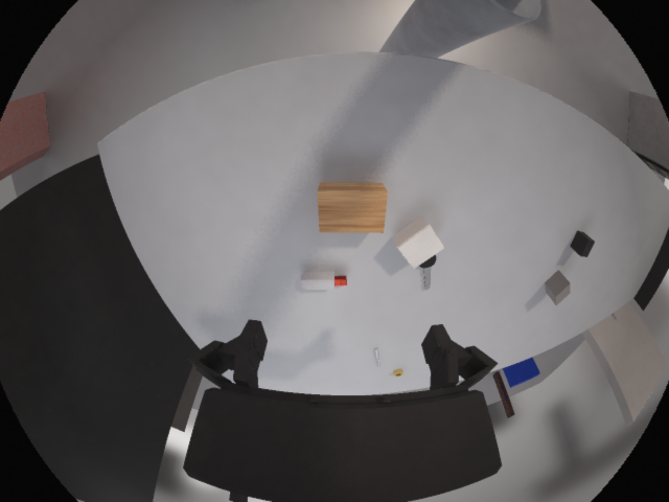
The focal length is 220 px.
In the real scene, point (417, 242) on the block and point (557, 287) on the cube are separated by 27.2 centimeters, point to point.
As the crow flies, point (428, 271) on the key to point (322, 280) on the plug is 10.8 centimeters.
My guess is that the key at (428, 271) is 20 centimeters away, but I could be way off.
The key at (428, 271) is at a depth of 21.6 centimeters.
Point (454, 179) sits 16.5 centimeters from the camera.
